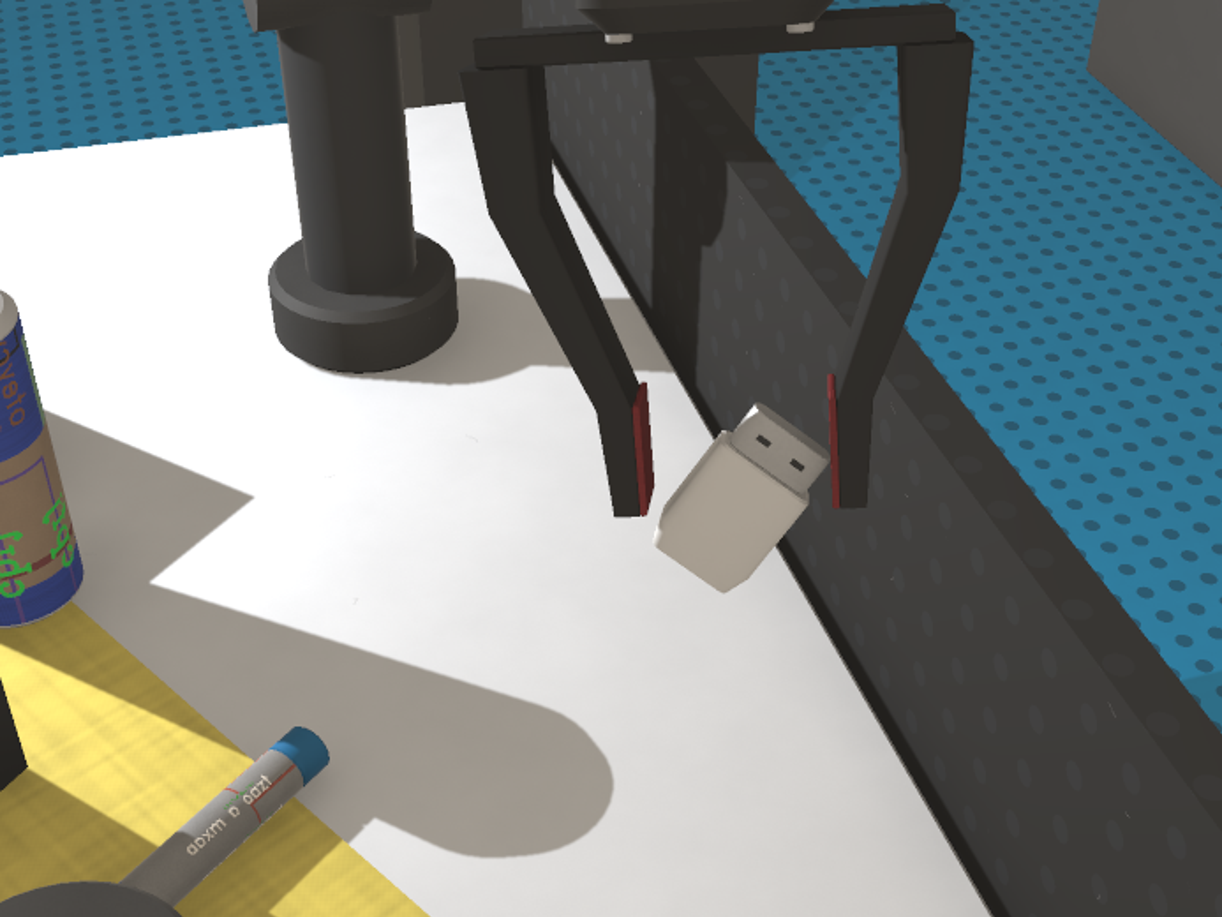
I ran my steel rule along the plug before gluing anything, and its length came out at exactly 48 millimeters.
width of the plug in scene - 29 millimeters.
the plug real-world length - 48 millimeters.
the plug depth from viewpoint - 461 millimeters.
